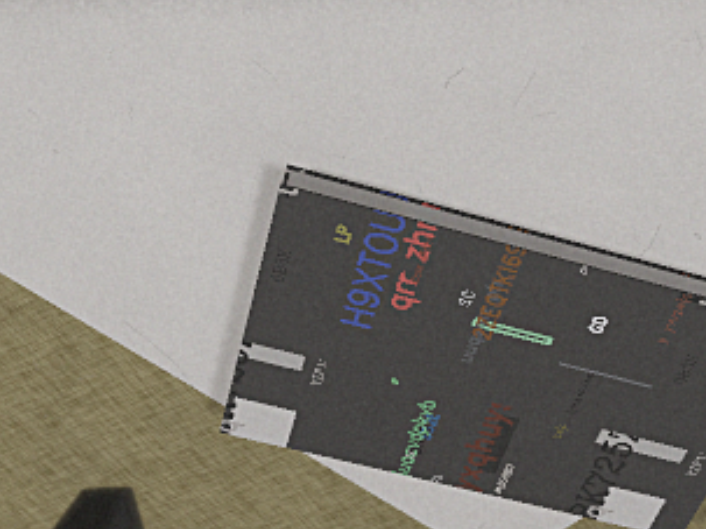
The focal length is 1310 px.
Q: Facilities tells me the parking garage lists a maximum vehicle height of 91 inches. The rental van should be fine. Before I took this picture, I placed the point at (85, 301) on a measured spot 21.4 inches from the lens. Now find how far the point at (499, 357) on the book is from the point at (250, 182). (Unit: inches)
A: around 4.6 inches
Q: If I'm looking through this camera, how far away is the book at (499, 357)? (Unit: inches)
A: around 20.2 inches
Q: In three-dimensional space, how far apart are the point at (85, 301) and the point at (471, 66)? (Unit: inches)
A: around 7.6 inches
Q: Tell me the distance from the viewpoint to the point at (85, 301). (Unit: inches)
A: 21.4 inches
